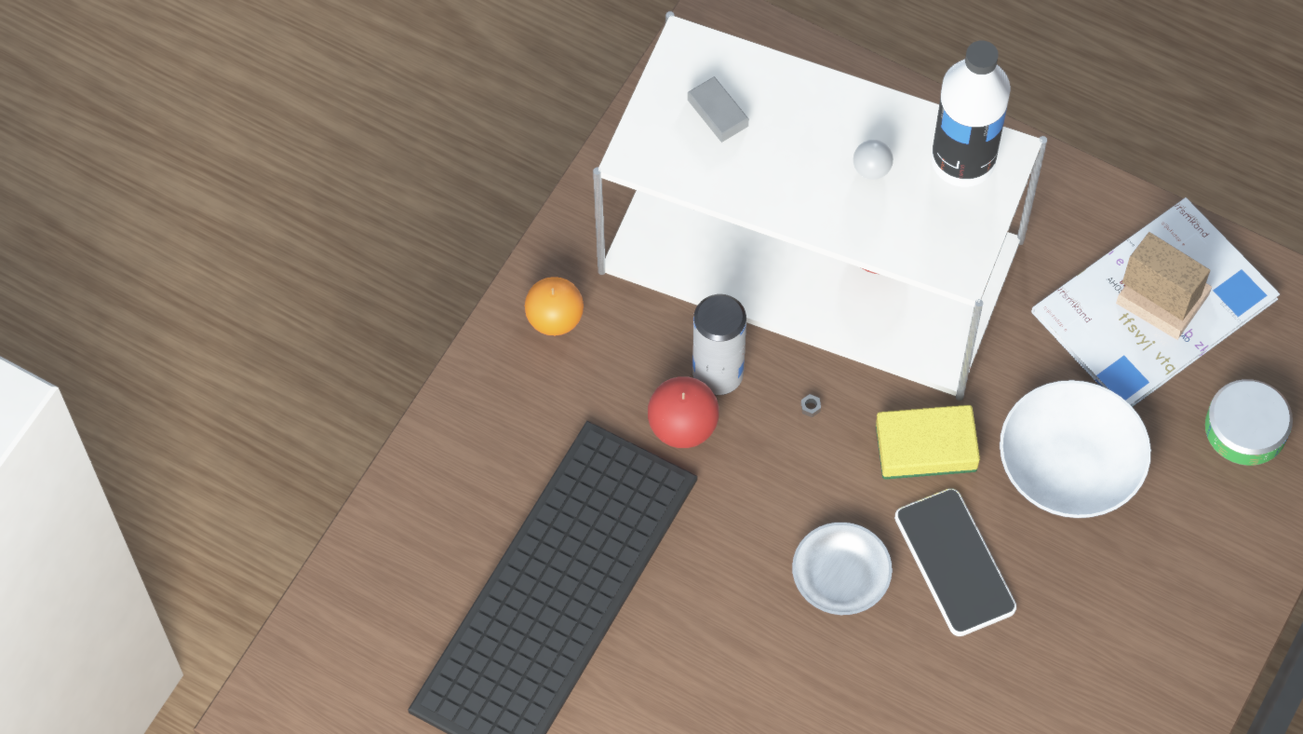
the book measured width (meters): 0.15
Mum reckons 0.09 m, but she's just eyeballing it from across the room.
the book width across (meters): 0.15
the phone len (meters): 0.15
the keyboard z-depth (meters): 2.93
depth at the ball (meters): 2.88
